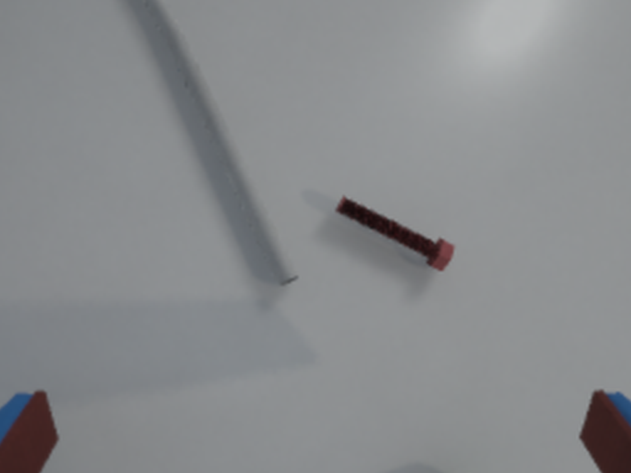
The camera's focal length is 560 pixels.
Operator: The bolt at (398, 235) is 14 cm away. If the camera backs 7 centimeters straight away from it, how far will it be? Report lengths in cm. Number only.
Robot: 21
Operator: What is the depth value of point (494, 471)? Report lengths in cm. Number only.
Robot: 13
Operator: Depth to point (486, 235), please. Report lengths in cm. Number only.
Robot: 15.4
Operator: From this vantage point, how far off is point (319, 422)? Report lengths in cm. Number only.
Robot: 12.3
